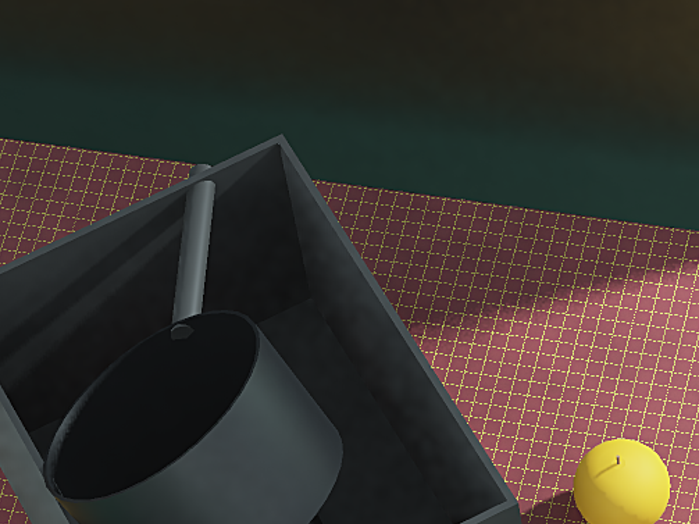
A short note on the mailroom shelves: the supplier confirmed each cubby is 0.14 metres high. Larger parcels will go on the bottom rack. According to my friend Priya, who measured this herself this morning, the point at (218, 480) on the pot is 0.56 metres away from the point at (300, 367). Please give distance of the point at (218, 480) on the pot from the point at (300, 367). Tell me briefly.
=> 0.56 metres
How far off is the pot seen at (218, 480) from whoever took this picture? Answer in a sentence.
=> It's 4.81 metres away.
